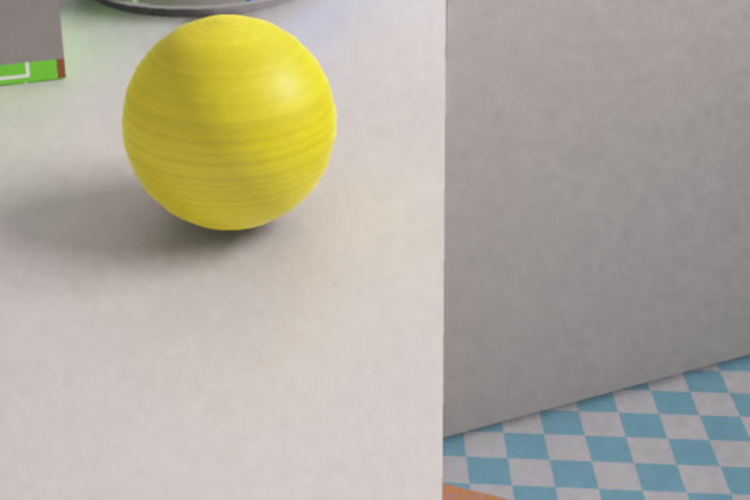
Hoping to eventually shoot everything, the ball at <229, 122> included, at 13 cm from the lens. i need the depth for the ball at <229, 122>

22.8 cm

